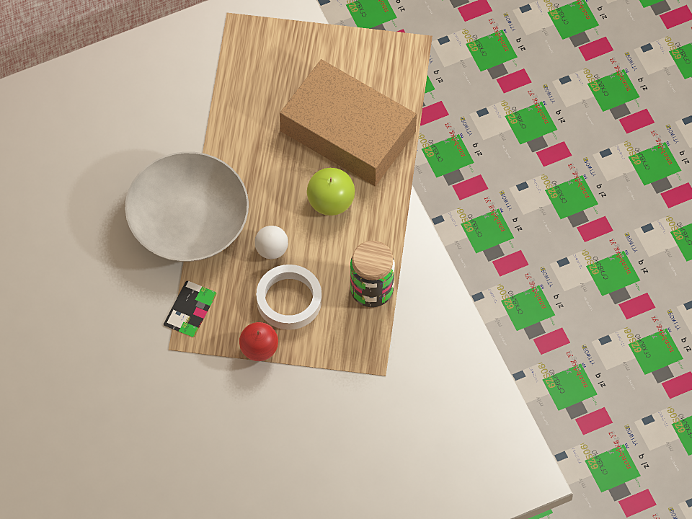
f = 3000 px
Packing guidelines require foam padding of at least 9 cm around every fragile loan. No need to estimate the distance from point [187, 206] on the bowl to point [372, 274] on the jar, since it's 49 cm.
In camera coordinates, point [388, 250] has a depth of 636 cm.
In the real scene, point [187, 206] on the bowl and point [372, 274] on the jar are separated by 49 cm, point to point.
